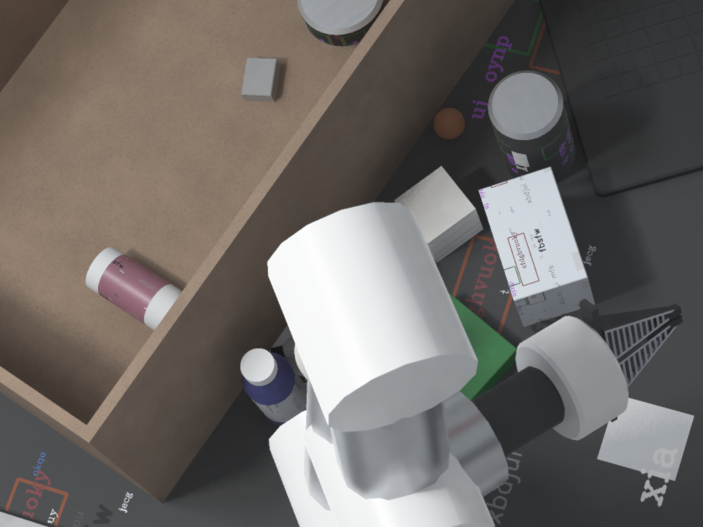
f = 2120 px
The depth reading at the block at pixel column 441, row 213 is 1.91 m.
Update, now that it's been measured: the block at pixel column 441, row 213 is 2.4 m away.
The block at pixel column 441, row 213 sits 2.4 m from the camera.
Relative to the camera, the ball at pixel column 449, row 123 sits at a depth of 2.47 m.
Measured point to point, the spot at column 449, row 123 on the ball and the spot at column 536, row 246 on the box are 0.22 m apart.
